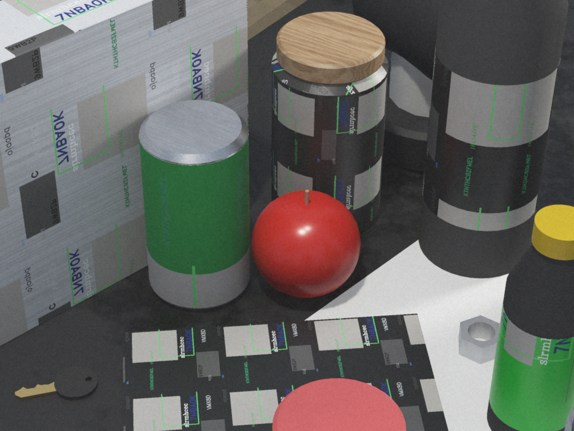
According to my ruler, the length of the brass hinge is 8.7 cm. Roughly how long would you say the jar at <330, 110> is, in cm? 11.9
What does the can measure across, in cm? 6.4
